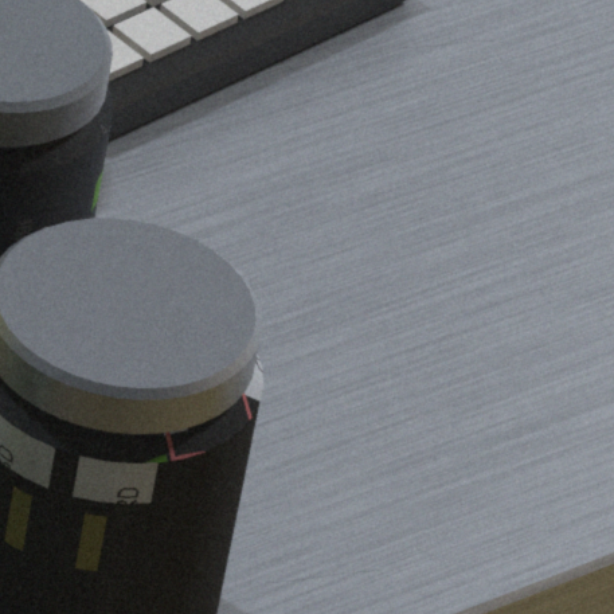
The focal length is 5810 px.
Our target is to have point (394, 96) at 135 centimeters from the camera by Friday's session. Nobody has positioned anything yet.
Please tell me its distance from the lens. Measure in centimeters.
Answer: The distance between the lens and point (394, 96) is 170 centimeters.
